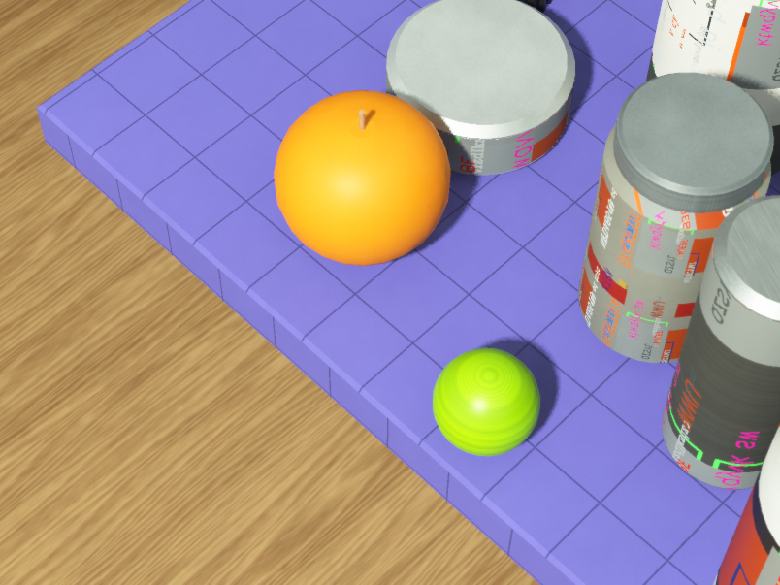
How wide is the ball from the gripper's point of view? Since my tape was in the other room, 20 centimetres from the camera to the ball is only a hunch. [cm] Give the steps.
Depth ≈ 66.3 cm
Endpoints: (433, 402), (539, 402)
Apparent size = 539 − 433 = 106 px
Focal length ≈ 1700 px
True size = depth × apparent size ÷ focal length = 66.3 × 106 ÷ 1700 = 4.1 cm
